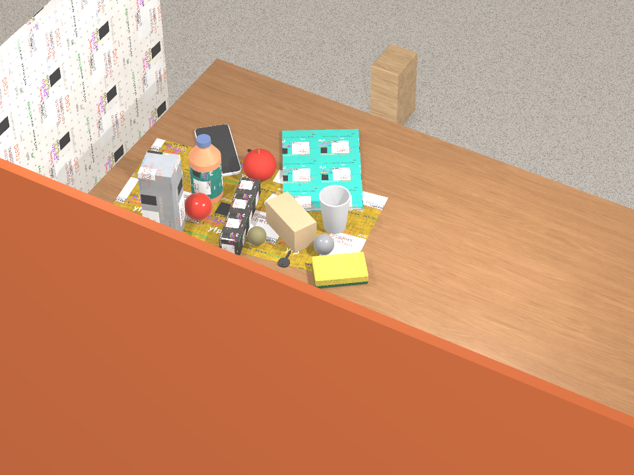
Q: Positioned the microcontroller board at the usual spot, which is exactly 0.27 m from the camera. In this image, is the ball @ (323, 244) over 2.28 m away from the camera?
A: yes
